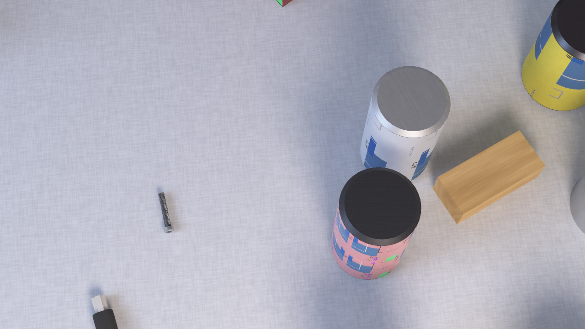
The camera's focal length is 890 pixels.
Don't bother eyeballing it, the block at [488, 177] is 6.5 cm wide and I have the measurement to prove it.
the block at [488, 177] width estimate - 6.5 cm
